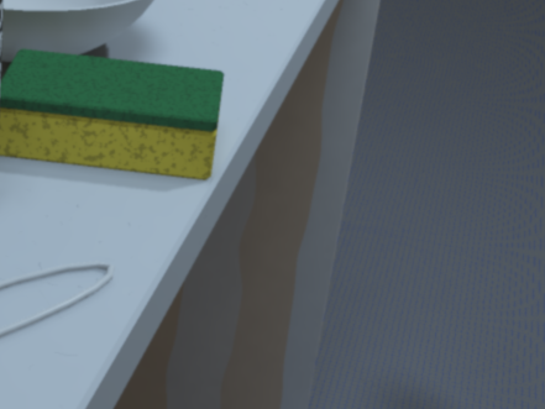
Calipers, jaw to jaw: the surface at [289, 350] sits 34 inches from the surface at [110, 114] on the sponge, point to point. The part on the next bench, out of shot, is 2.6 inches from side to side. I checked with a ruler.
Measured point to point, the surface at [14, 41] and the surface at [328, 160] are 26.8 inches apart.
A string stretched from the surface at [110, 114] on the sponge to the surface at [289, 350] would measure 34 inches.
